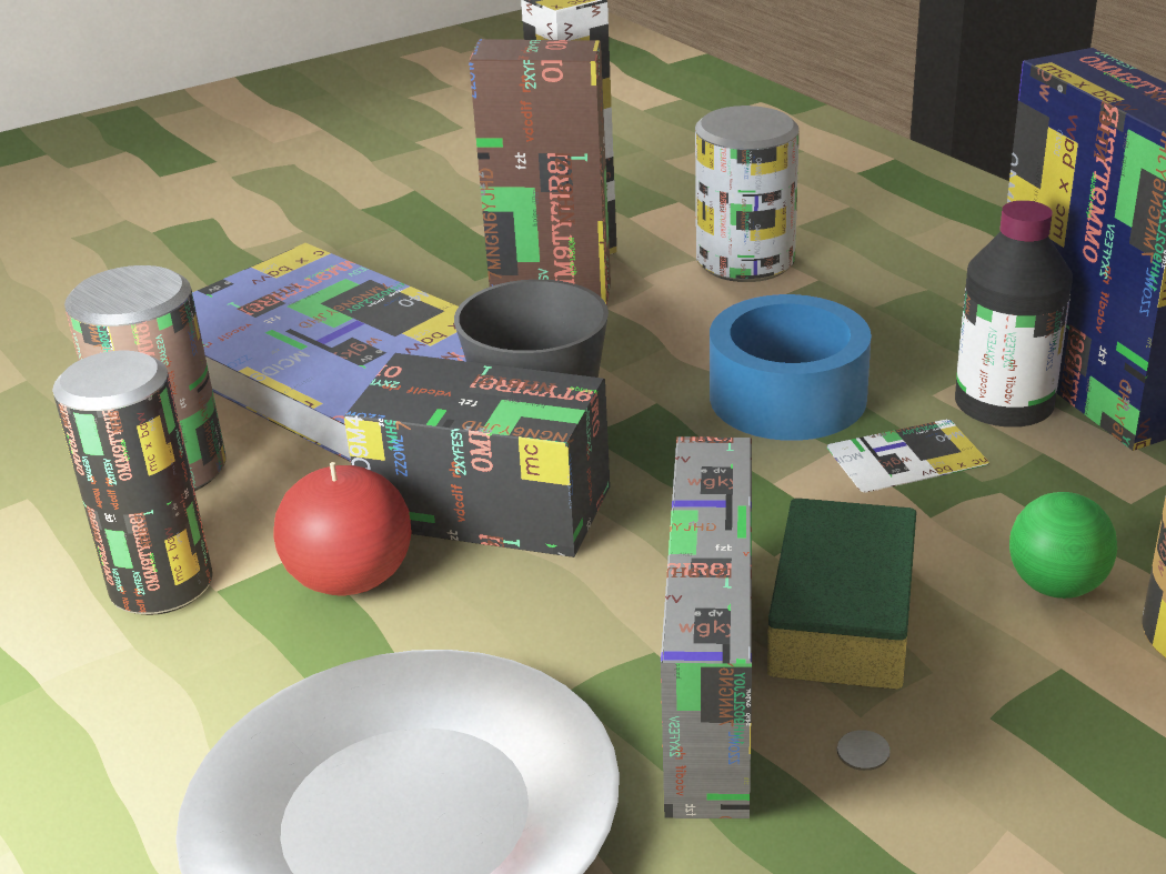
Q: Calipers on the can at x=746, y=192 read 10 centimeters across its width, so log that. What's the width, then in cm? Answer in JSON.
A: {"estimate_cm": 10}
